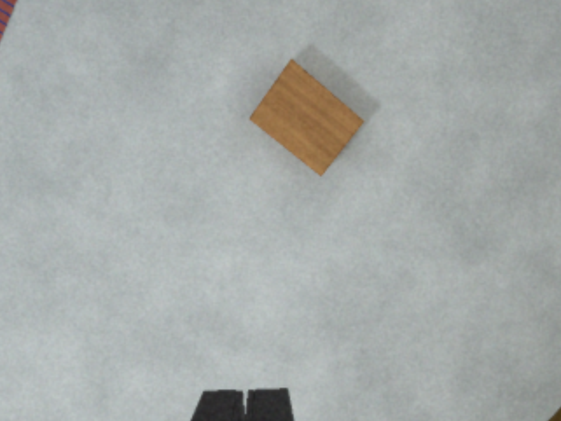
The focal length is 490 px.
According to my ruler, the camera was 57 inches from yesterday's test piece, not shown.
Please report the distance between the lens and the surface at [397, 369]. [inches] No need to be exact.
17
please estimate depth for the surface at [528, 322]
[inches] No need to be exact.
17
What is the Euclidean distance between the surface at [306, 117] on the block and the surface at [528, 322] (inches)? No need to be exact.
11
